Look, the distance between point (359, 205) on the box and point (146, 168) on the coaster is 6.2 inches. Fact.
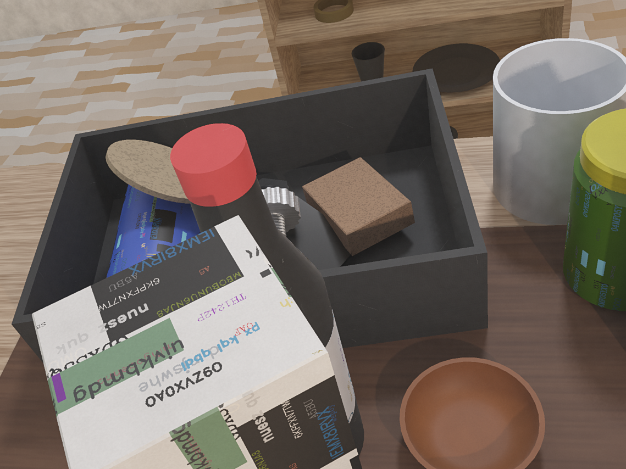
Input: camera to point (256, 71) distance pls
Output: Point (256, 71) has a depth from the camera of 98.7 inches.
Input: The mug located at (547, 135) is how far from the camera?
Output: The camera is separated from the mug located at (547, 135) by 17.9 inches.
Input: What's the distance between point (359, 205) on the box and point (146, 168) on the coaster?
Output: A straight line from point (359, 205) on the box to point (146, 168) on the coaster would be 6.2 inches long.
